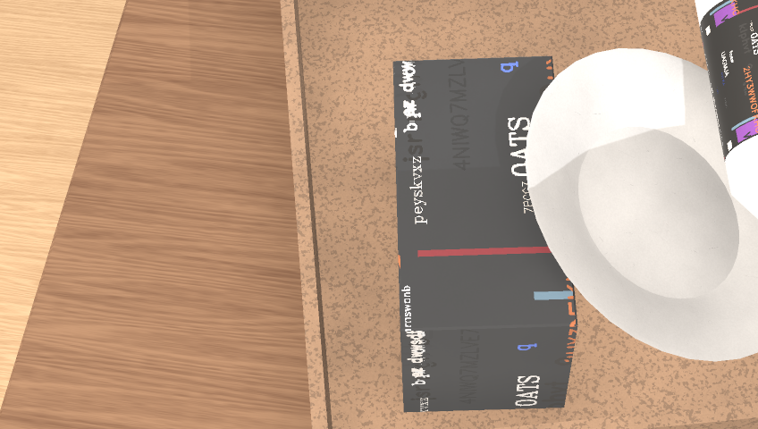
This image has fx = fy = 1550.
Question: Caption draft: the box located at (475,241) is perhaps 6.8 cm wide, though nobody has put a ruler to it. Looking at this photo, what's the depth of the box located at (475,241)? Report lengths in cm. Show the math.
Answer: Real size: about 5.7 cm
Endpoints: (398, 237), (540, 232)
Size in the image = sqrt((540 - 398)^2 + (237 - 232)^2) = 142 px
Distance from the camera = focal length * real size / size in the image = 1550 * 5.7 / 142 = 62.2 cm
